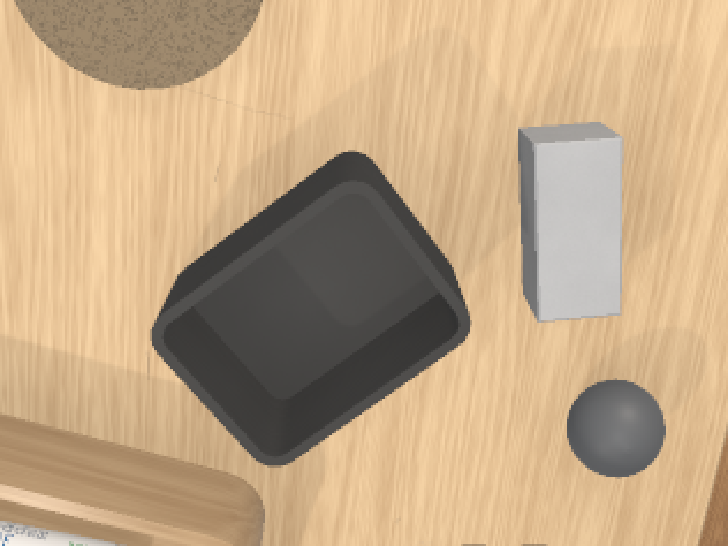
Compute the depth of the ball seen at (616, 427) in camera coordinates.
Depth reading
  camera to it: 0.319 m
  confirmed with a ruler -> 0.319 m.
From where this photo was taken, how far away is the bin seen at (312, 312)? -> Approximately 0.335 m.
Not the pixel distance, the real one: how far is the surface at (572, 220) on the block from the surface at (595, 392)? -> Approximately 0.066 m.
